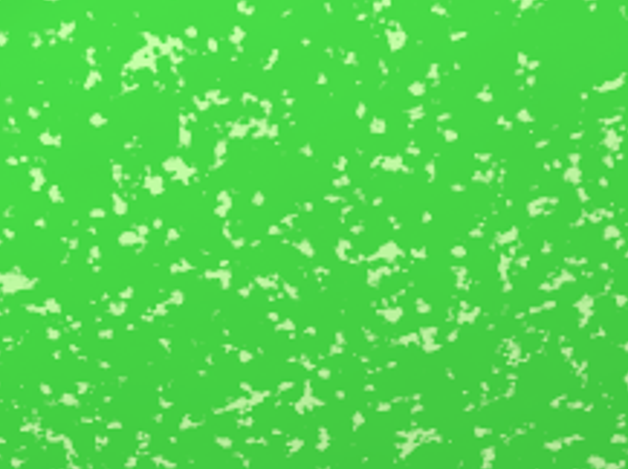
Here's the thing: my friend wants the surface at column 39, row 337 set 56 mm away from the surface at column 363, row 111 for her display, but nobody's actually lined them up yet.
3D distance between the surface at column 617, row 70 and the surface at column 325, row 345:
154 mm
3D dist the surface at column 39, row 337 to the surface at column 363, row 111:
163 mm
